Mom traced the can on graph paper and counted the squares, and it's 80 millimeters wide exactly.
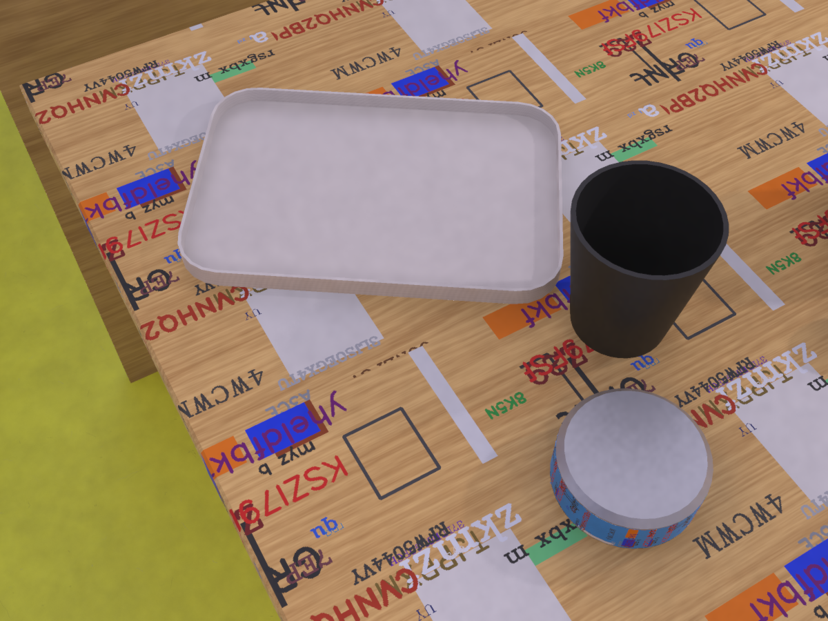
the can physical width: 80 millimeters
